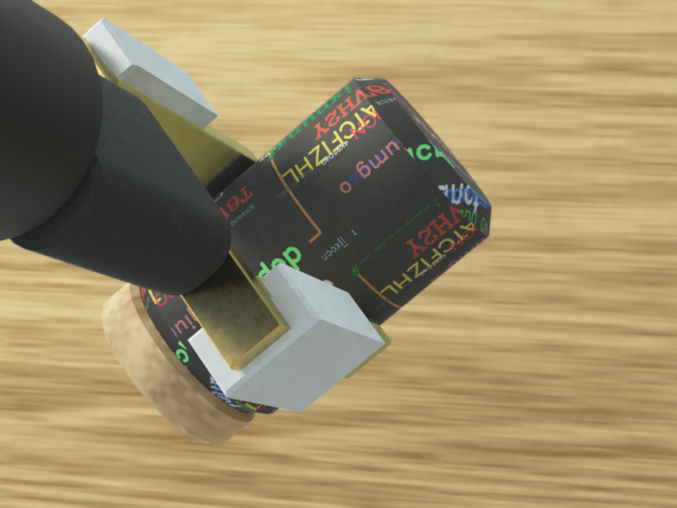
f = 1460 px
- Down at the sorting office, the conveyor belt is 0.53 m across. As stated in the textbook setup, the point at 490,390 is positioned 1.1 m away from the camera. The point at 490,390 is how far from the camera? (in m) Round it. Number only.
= 1.1
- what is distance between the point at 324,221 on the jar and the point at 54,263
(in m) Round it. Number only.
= 0.62
